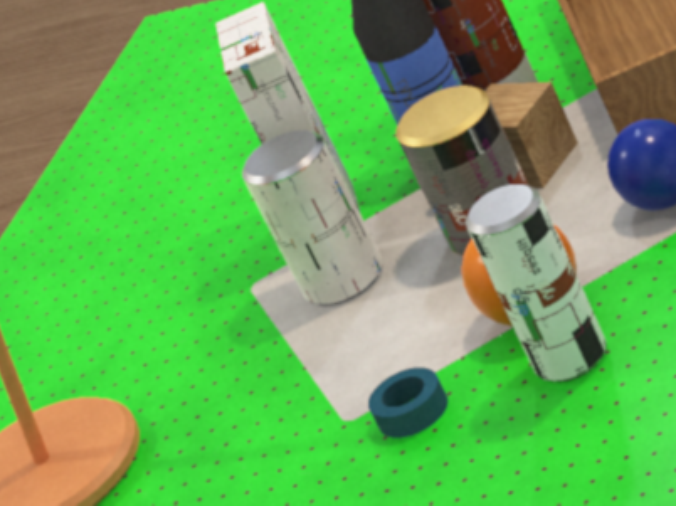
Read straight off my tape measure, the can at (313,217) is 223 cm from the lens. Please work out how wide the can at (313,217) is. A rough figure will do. 7 cm
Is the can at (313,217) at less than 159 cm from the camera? No
